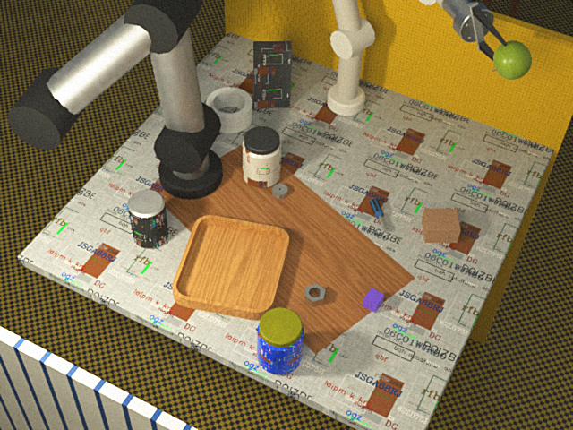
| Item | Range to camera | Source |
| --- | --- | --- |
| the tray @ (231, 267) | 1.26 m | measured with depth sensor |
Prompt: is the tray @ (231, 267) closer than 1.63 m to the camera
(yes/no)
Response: yes

